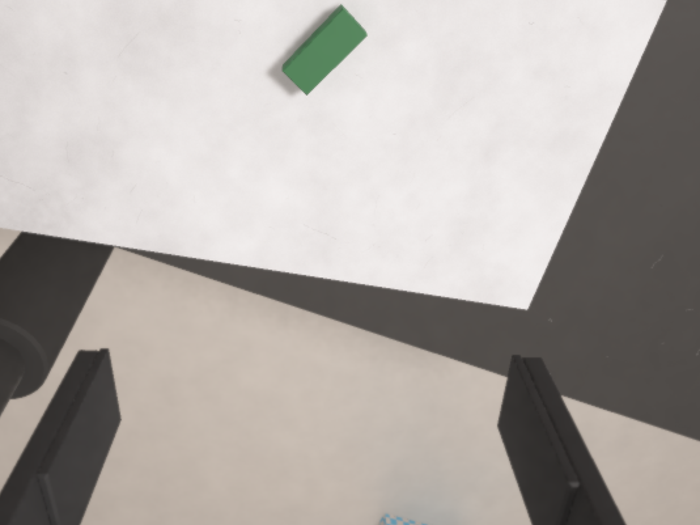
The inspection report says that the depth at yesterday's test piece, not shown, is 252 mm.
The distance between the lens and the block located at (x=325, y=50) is 392 mm.
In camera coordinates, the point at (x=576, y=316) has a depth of 538 mm.
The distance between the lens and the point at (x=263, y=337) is 1591 mm.
